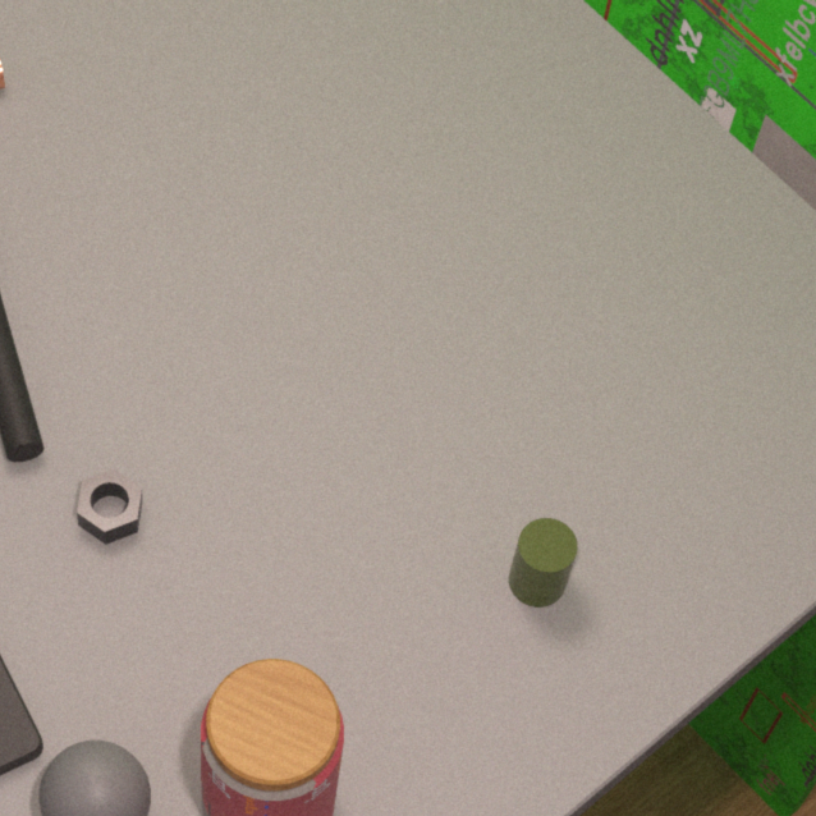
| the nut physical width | 0.04 m. |
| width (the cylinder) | 0.03 m. |
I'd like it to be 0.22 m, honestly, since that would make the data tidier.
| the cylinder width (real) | 0.03 m. |
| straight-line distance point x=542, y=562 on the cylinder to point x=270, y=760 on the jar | 0.25 m. |
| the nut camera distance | 1.59 m. |
